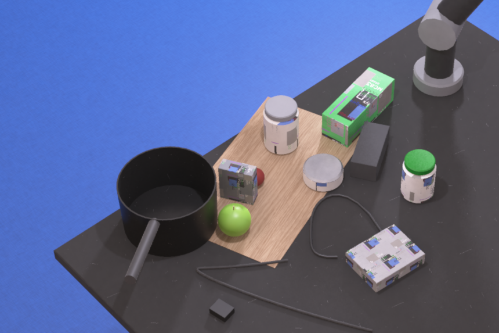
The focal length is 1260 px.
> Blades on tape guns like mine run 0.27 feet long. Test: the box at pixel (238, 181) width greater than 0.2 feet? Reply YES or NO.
YES.
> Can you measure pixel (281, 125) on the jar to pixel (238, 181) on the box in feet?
0.5
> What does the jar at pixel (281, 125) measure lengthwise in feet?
0.4
